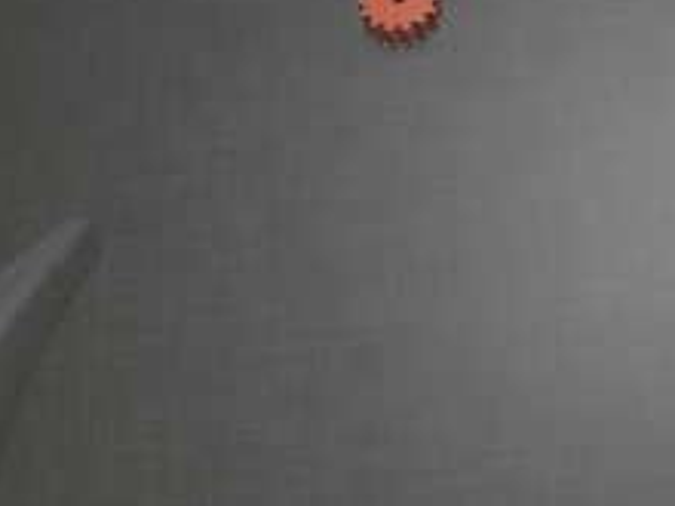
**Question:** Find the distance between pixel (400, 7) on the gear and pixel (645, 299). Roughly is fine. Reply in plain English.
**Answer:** approx 7 inches

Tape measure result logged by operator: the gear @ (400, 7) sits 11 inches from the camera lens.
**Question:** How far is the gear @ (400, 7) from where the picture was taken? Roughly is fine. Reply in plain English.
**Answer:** Based on your figure, 11 inches.

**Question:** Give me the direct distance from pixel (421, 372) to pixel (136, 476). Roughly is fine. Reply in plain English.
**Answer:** I get 5 inches.

